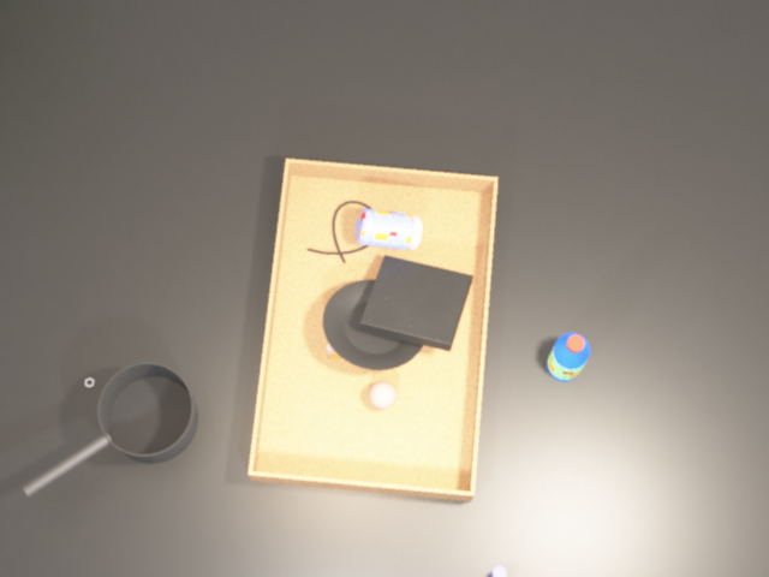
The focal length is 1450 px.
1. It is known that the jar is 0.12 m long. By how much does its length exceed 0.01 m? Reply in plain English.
It works out to 0.11 m.
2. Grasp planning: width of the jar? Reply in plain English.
0.06 m
